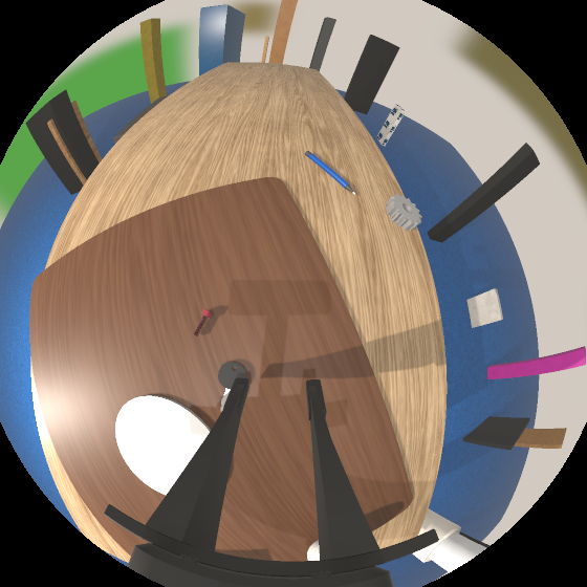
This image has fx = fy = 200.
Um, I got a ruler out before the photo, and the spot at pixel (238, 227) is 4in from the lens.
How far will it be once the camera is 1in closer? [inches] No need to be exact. 3in
